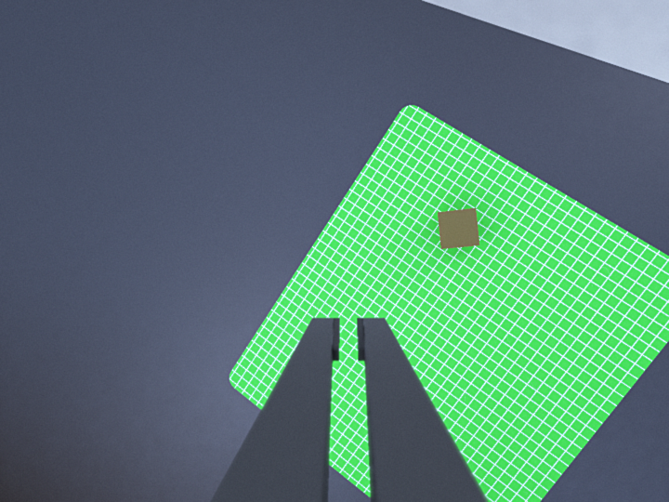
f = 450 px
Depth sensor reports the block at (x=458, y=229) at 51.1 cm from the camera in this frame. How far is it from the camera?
51.1 cm
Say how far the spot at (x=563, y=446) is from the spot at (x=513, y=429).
5.7 cm
